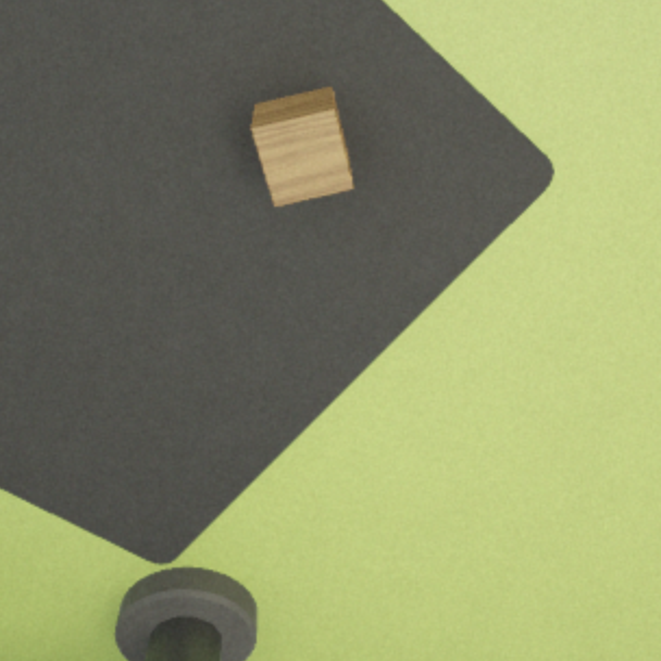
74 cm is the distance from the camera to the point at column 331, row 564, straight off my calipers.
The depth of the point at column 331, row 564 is 74 cm.
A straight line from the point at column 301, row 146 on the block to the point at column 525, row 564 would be 46 cm long.
